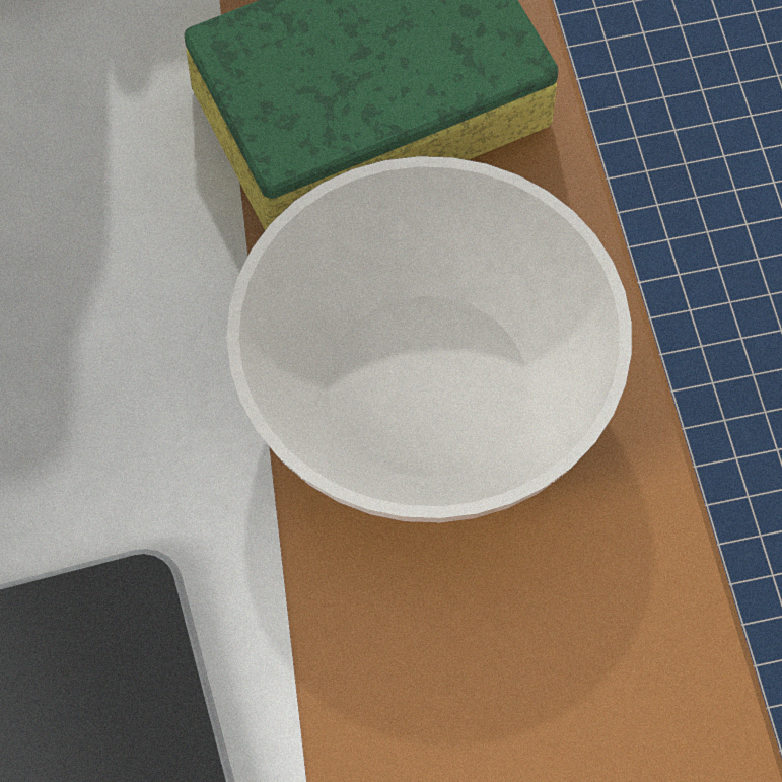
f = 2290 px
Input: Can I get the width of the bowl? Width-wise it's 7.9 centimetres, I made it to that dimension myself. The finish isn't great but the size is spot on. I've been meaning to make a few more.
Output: 7.9 centimetres.
